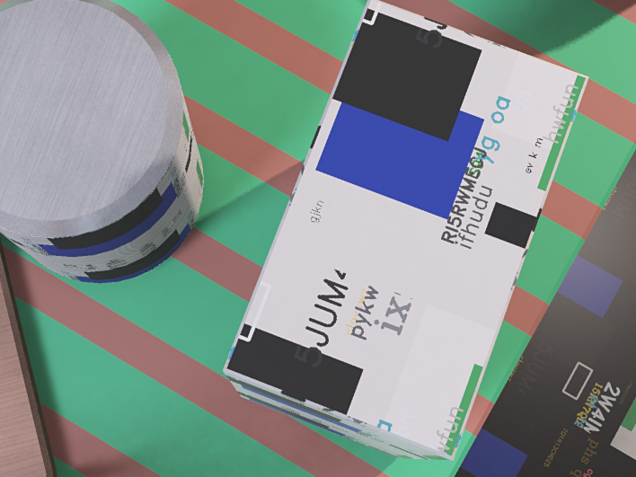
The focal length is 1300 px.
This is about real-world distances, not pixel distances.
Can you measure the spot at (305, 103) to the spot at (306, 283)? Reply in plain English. Close to 17.6 centimeters.
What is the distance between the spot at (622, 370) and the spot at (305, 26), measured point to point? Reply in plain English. Close to 73.4 centimeters.
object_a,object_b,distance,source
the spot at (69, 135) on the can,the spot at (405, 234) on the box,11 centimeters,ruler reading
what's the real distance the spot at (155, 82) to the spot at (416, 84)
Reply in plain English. I get 8.6 centimeters.
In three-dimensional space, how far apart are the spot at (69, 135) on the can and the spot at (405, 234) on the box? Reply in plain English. Straight line: 11 centimeters.
